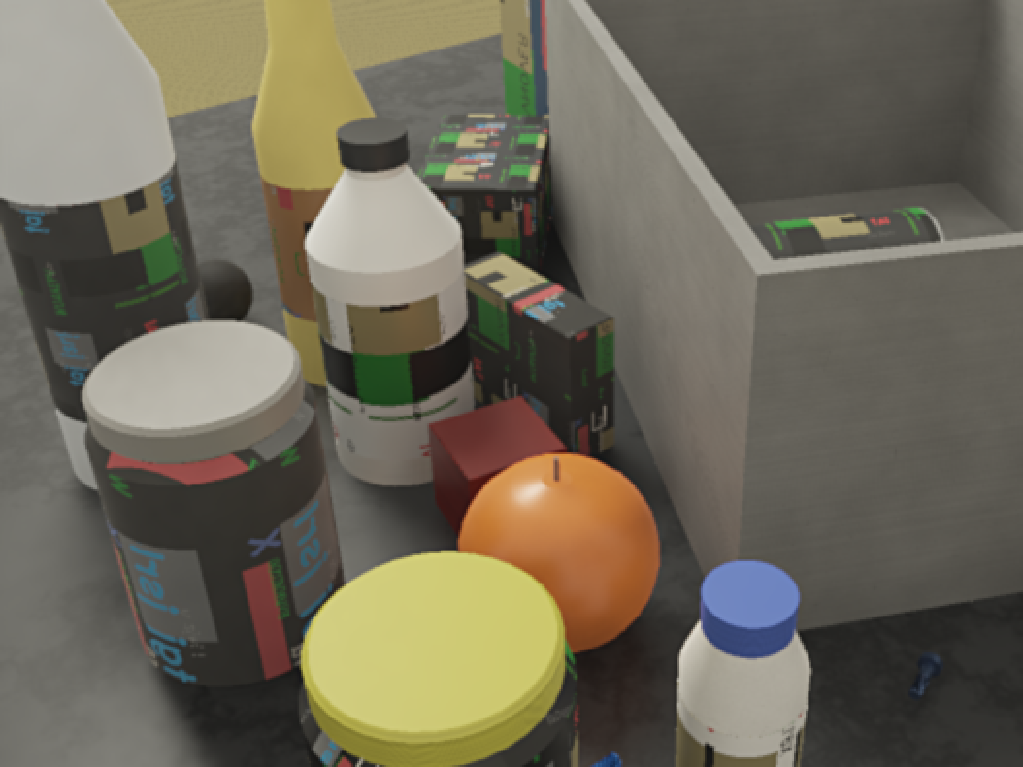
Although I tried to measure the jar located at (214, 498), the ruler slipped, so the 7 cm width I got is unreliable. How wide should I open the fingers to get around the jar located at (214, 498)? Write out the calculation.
Depth ≈ 45.6 cm
Opposite edges: (112, 533), (327, 472)
Span in the image = √((327 − 112)² + (533 − 472)²) = 223 px
Focal length ≈ 1230 px
Real span = depth × span in the image ÷ focal length = 45.6 × 223 ÷ 1230 = 8.3 cm
